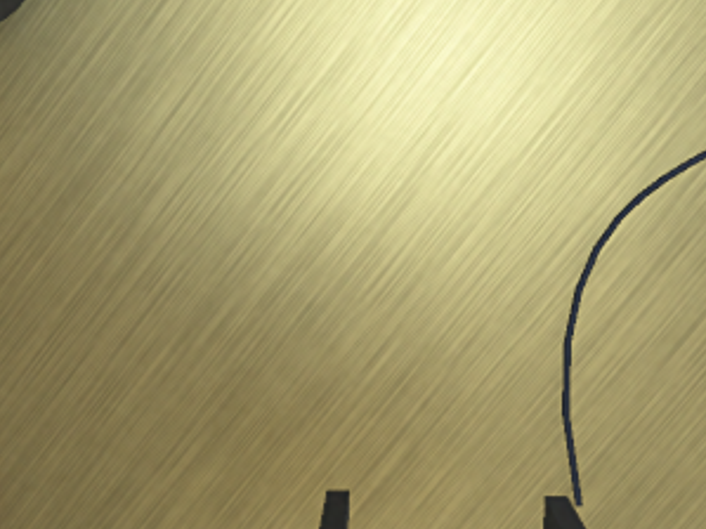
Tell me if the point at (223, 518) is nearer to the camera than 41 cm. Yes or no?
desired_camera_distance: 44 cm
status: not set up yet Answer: Yes.
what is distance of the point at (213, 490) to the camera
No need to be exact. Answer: Around 35 cm.
